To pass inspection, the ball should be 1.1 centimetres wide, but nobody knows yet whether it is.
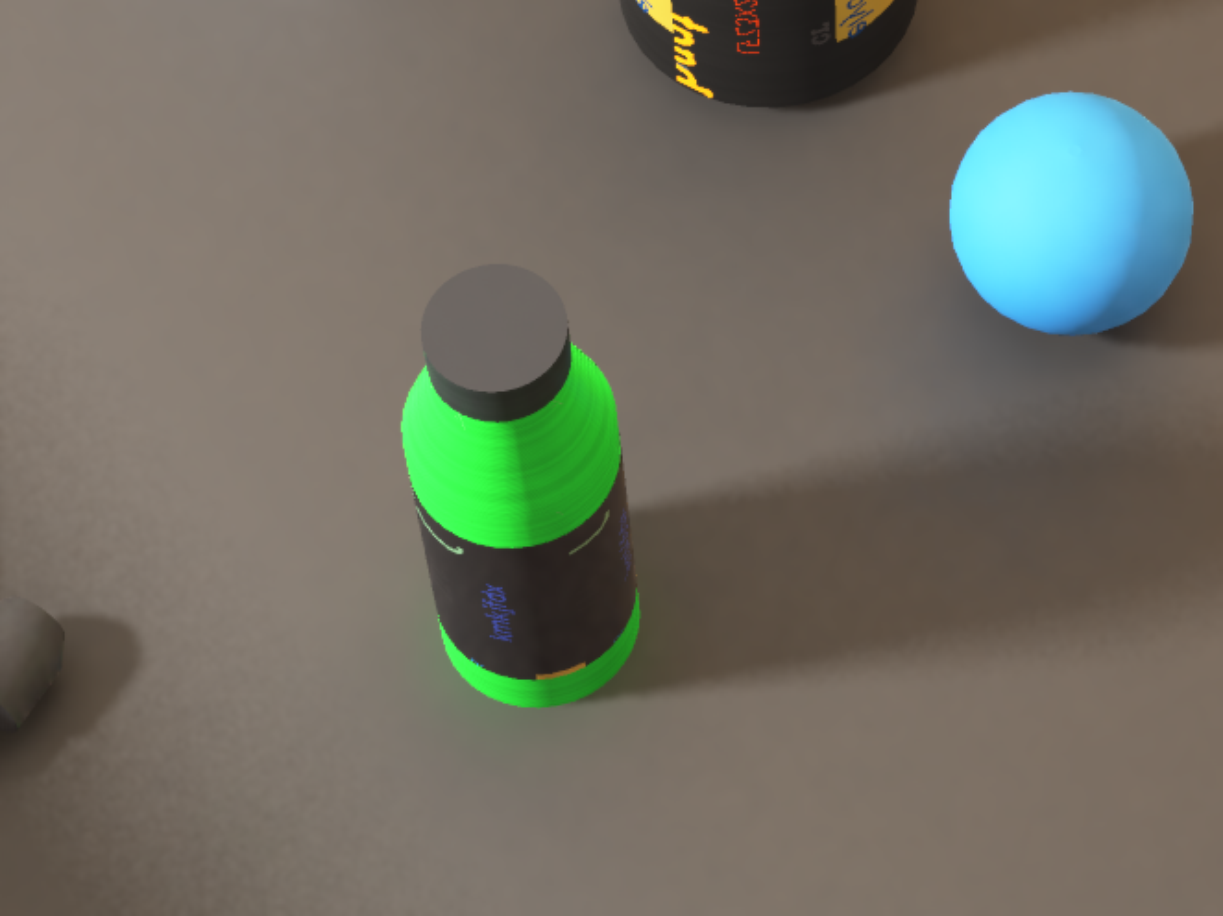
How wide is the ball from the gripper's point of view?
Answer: 5.6 centimetres
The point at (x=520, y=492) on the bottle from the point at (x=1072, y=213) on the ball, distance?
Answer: 15.9 centimetres
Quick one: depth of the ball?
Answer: 107.1 centimetres
